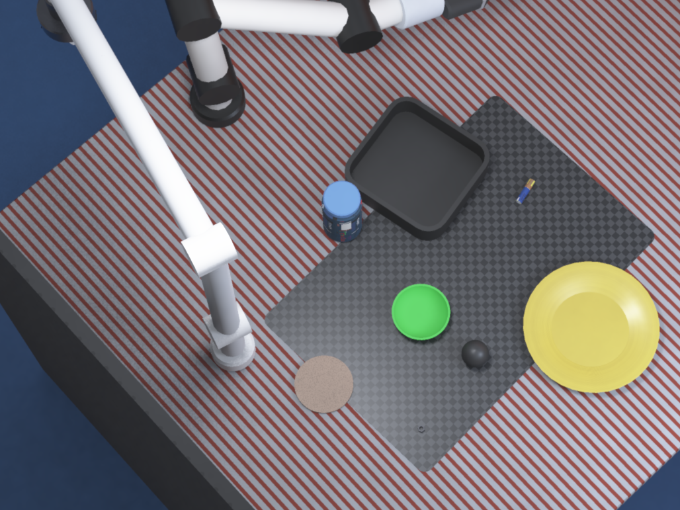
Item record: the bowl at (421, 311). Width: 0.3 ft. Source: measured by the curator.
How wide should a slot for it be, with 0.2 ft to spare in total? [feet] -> 0.5
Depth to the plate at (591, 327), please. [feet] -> 9.7
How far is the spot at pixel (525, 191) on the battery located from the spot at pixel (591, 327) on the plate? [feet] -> 0.8
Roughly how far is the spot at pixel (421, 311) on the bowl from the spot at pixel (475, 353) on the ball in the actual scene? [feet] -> 0.4
